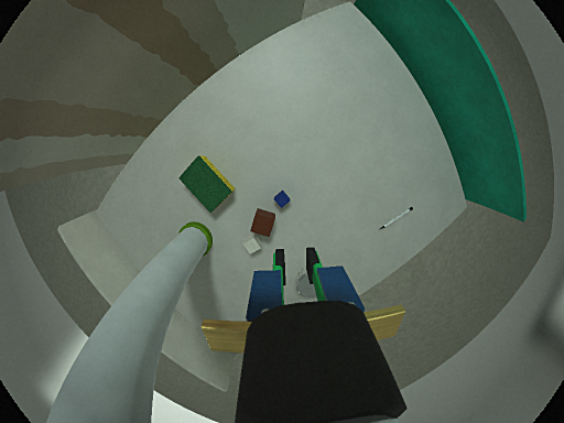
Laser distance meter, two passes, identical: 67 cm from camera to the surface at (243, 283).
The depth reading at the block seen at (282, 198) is 55.6 cm.
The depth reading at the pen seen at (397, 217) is 59.9 cm.
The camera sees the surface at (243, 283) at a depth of 67 cm.
